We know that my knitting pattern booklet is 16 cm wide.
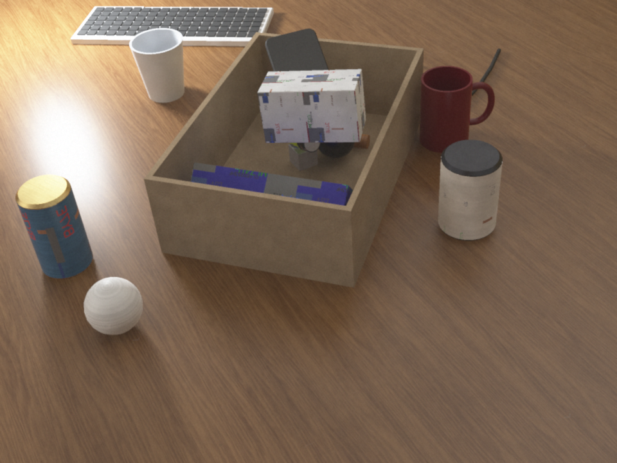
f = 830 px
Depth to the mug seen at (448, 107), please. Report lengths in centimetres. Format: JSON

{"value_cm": 115}

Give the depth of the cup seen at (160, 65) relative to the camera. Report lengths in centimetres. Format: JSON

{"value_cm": 130.4}

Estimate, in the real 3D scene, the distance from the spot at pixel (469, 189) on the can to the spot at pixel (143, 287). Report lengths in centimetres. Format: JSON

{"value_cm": 41.8}

